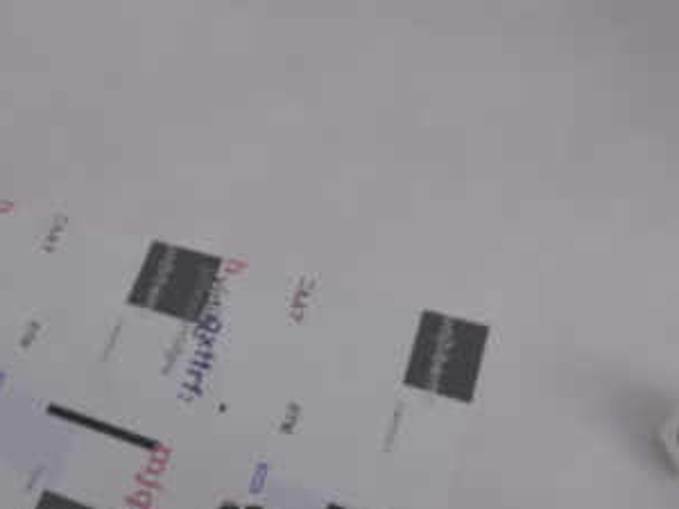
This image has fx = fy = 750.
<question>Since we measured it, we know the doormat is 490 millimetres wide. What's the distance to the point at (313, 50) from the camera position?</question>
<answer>253 millimetres</answer>
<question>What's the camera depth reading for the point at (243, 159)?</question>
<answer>237 millimetres</answer>
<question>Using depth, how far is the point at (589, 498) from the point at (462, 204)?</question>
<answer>84 millimetres</answer>
